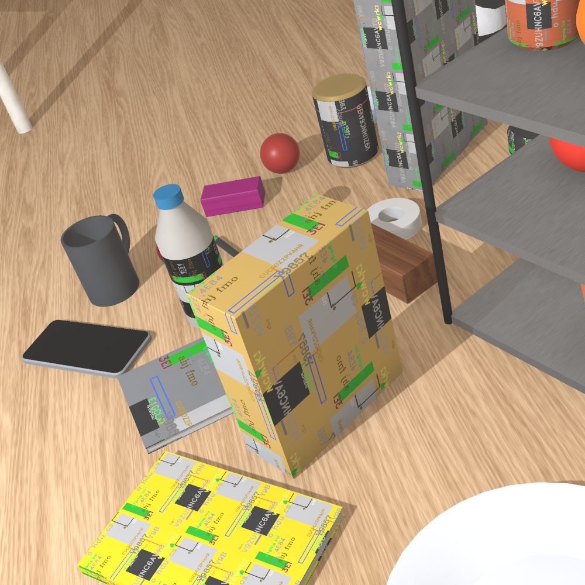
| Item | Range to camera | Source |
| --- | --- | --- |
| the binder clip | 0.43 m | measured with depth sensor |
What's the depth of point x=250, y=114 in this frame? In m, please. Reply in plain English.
Relative to the camera, point x=250, y=114 sits at a depth of 1.388 m.
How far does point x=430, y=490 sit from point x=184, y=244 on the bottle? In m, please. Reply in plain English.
Measured in 3D, the distance from point x=184, y=244 on the bottle to point x=430, y=490 is 0.367 m.
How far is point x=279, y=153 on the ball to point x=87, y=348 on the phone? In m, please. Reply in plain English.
Measured point to point, point x=279, y=153 on the ball and point x=87, y=348 on the phone are 0.386 m apart.
